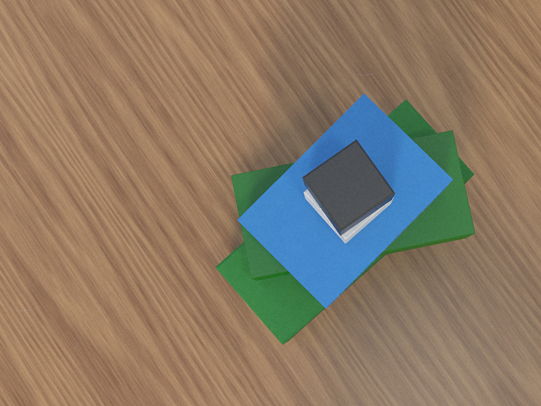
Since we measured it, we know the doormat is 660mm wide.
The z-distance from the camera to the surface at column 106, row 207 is 687mm.
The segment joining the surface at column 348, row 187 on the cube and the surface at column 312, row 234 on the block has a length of 64mm.
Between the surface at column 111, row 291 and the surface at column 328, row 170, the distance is 271mm.
